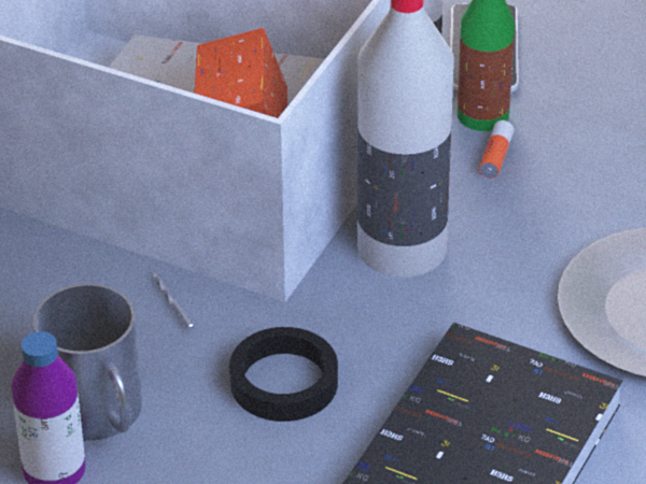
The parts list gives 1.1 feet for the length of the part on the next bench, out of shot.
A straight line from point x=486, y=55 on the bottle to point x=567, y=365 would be 1.3 feet long.
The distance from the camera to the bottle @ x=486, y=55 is 7.8 feet.
